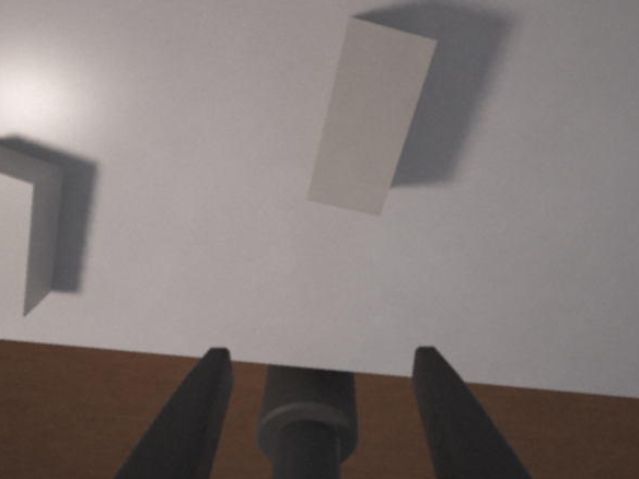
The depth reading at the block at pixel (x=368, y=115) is 214 millimetres.
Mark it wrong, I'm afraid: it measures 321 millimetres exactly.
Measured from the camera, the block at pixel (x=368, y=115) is 321 millimetres away.
